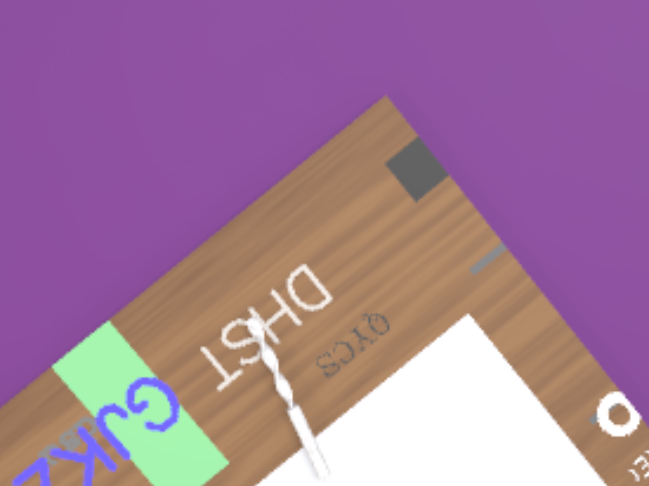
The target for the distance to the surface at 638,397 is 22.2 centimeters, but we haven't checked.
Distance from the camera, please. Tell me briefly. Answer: 36.7 centimeters or so.
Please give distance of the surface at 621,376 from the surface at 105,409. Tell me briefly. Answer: Around 17.3 centimeters, point to point.
